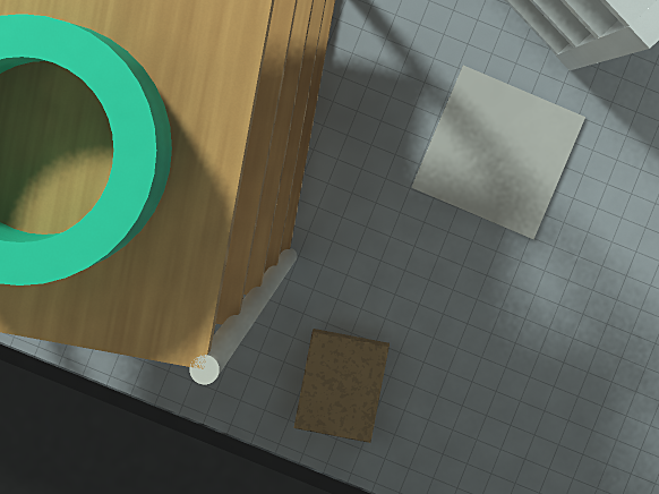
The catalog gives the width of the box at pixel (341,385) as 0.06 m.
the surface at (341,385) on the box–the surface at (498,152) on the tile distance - 0.22 m
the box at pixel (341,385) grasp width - 0.06 m
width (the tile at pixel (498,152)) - 0.1 m
